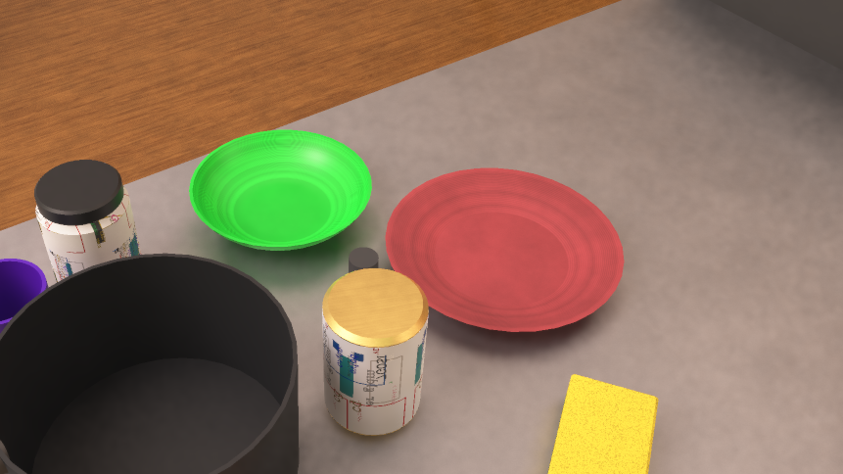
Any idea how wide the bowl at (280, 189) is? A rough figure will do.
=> approximately 17 cm
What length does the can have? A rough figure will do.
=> approximately 12 cm
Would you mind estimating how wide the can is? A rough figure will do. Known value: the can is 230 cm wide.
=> That 230 cm doesn't fit this picture. I'd estimate 7 cm.
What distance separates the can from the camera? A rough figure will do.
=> approximately 60 cm
